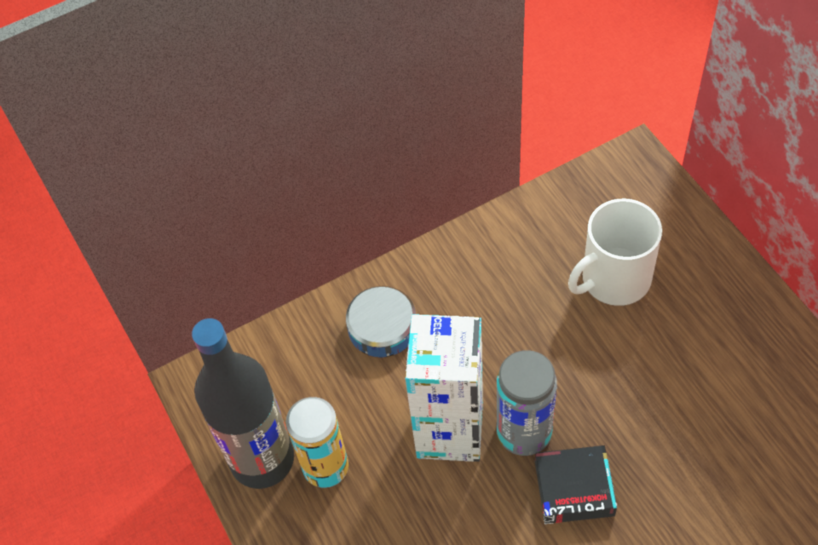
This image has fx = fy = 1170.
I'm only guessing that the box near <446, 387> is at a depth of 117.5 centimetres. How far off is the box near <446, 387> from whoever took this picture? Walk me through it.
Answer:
Real span ≈ 7.7 cm
Edges: (406, 387), (481, 387)
Span in the image = 481 - 406 = 75 px
Distance from the camera = focal length * real span / span in the image = 1170 * 7.7 / 75 = 120.1 cm
